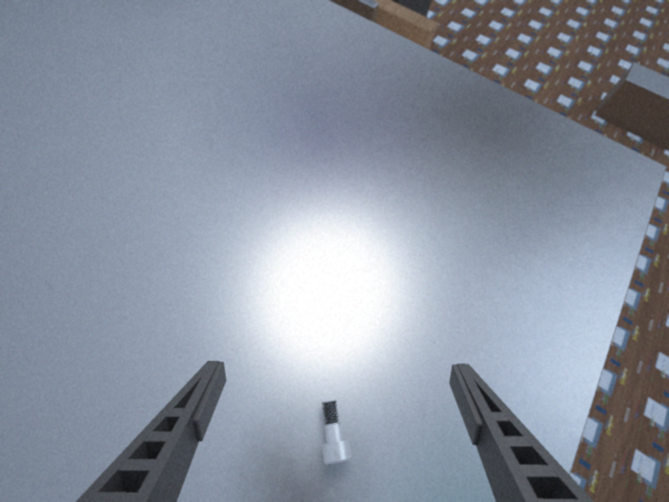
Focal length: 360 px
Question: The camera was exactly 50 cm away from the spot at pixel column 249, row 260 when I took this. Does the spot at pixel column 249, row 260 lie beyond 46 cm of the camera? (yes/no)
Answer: yes

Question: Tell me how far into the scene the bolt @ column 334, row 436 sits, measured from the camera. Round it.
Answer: The camera is 39 cm from the bolt @ column 334, row 436.

